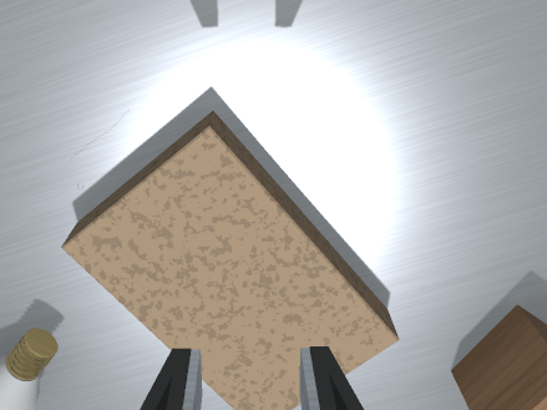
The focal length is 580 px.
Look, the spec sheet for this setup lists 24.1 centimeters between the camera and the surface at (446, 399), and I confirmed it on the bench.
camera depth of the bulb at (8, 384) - 20.5 centimeters
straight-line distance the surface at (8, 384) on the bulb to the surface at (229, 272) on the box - 9 centimeters
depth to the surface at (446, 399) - 24.1 centimeters
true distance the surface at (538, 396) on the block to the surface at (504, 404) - 1.4 centimeters
